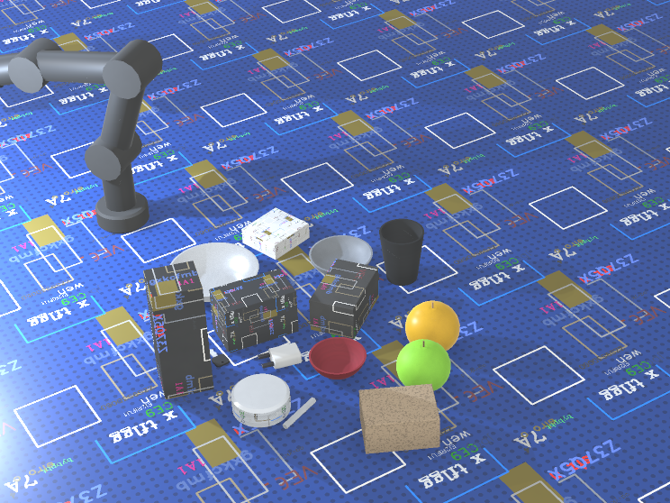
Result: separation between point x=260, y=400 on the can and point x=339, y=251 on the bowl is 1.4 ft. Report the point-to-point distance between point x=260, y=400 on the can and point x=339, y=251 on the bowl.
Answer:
1.4 ft.
